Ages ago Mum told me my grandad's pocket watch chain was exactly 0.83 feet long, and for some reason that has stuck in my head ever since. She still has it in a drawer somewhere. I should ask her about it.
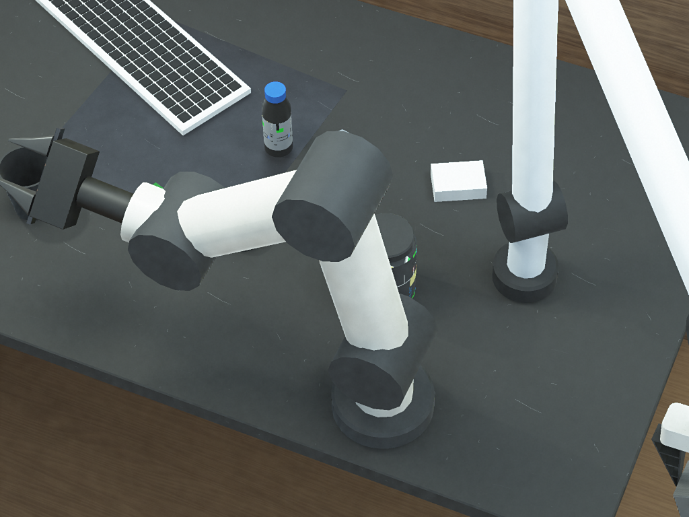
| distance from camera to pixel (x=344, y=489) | 10 feet. |
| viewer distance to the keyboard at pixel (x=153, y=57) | 9 feet. |
